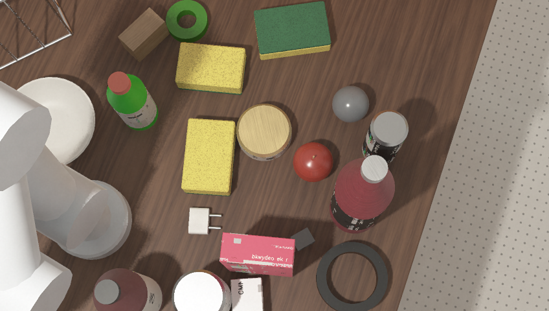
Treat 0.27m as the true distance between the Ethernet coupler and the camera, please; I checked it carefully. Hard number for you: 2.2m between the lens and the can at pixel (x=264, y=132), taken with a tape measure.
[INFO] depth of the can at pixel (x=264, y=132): 2.2m
